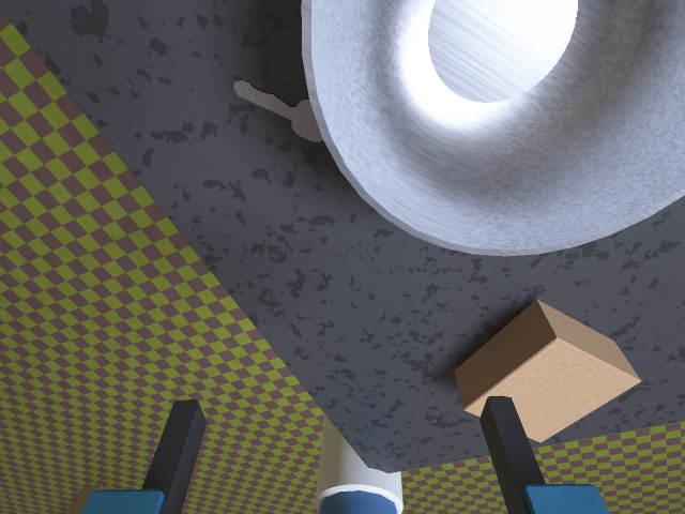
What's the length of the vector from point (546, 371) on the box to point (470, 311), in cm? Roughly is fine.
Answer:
Close to 6 cm.
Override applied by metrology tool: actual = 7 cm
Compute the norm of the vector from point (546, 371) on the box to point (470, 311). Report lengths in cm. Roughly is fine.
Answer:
From what you told me, 7 cm.
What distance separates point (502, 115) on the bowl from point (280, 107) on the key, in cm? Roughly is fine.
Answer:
13 cm
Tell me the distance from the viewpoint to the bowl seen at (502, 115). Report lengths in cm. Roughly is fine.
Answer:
23 cm.
